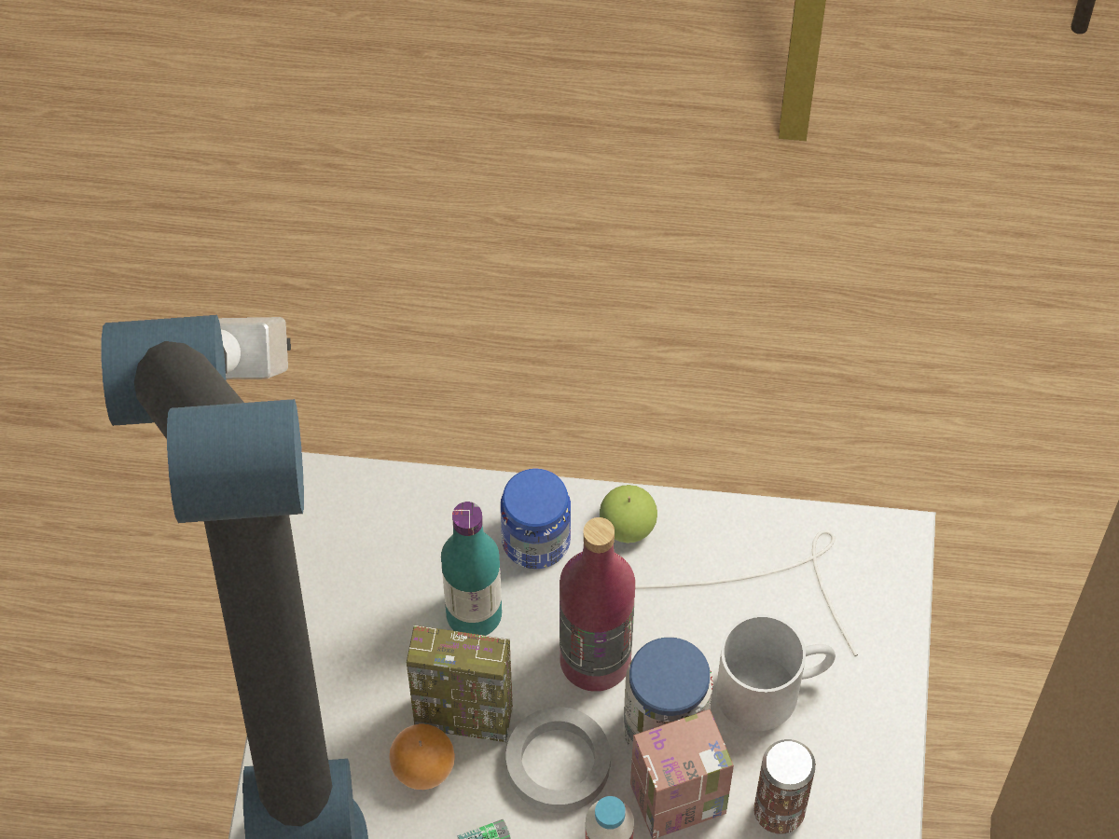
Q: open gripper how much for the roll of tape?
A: Approximately 0.11 metres.
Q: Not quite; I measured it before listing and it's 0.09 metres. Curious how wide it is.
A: The stated value is 0.09 metres.
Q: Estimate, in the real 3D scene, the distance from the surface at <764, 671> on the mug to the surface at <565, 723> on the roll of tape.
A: I get 0.19 metres.
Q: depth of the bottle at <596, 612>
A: 2.2 metres.
